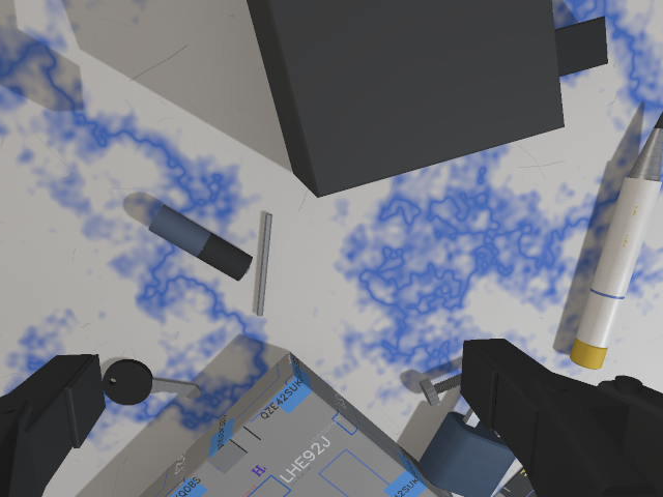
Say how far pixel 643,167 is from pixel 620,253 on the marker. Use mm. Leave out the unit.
44
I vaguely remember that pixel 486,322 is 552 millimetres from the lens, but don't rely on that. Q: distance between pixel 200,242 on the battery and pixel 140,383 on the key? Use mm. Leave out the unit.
88
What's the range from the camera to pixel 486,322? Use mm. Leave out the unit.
265
